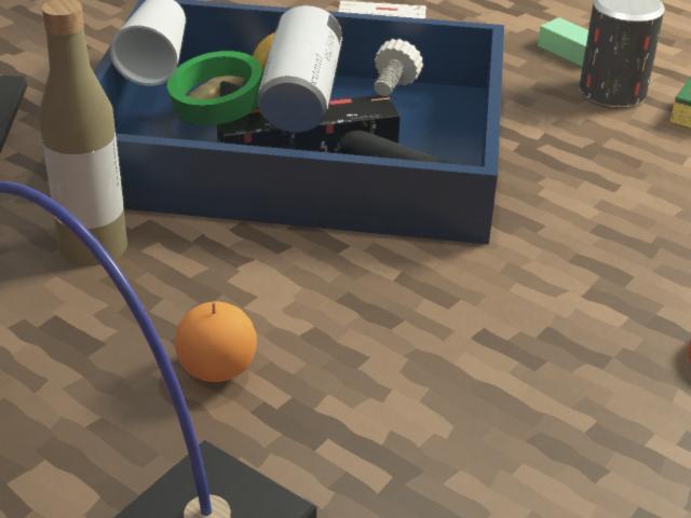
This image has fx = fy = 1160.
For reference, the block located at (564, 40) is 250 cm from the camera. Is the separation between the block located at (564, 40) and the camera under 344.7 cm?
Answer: Yes
